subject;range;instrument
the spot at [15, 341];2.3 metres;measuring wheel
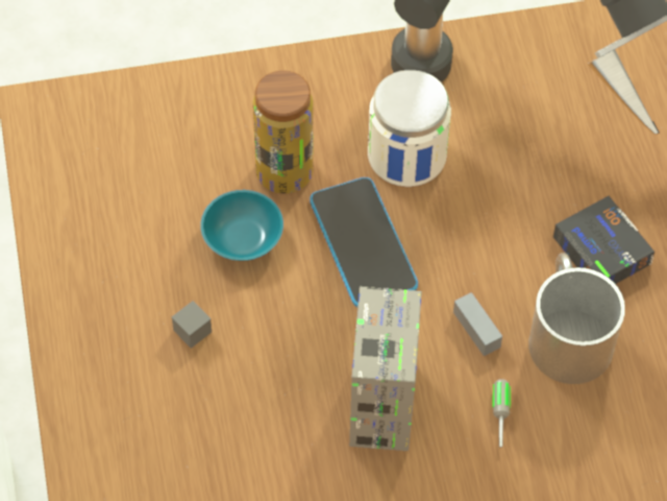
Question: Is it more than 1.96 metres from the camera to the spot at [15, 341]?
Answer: Yes

